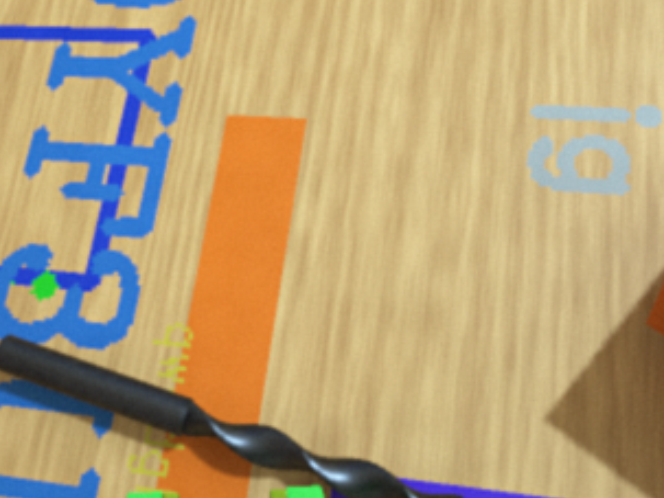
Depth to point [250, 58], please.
21.4 cm.
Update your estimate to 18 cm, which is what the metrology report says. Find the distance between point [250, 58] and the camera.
18 cm.
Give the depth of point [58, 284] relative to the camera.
16.8 cm.
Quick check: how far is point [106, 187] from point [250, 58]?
3.3 cm.
